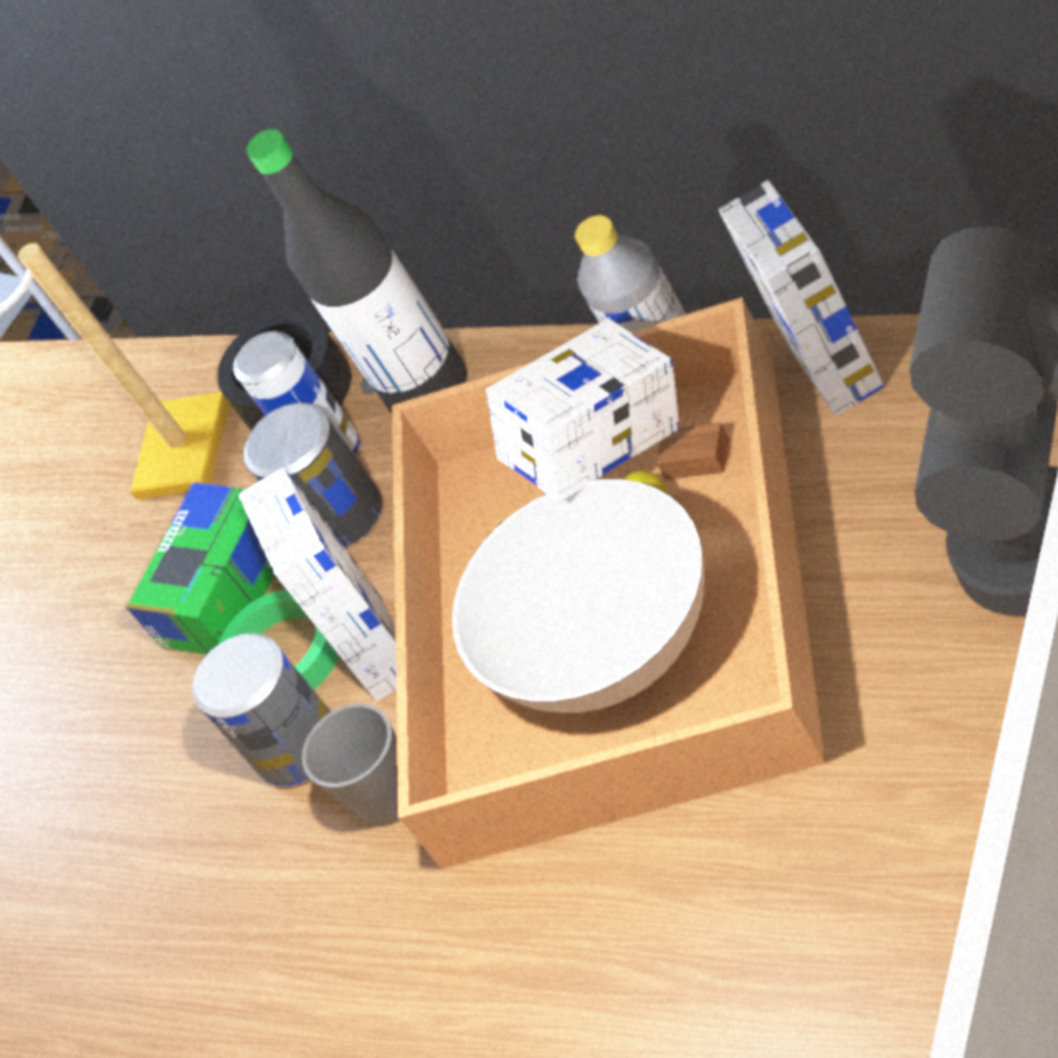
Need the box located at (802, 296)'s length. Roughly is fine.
0.2 metres end to end.
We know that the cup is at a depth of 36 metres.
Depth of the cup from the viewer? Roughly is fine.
Roughly 2.2 metres. The 36 metres figure must have the wrong number or unit.
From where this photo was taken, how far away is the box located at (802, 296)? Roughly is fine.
It's 2.2 metres away.
